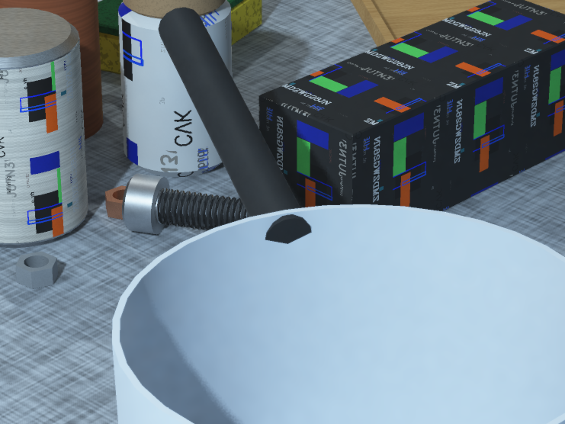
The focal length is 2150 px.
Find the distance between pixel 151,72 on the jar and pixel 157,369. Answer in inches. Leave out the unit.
12.1

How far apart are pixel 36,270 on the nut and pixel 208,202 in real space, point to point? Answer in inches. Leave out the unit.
3.9

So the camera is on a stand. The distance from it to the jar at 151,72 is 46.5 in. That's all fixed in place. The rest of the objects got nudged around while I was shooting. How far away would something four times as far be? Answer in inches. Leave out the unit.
186

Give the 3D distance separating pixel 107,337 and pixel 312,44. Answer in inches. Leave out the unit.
14.8

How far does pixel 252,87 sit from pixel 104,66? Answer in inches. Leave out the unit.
3.7

